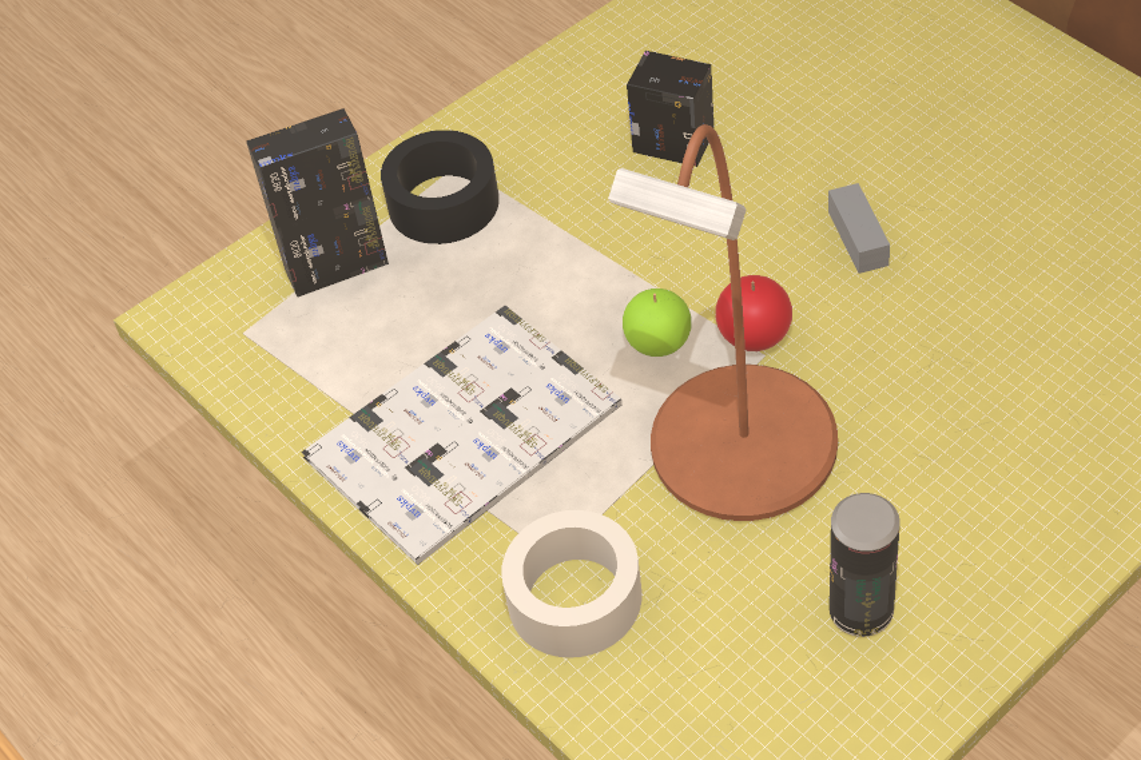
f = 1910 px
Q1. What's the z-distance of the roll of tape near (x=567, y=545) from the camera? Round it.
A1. 1.6 metres, roughly.

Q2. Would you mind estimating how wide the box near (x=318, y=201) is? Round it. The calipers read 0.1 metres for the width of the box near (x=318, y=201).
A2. 0.1 metres wide.

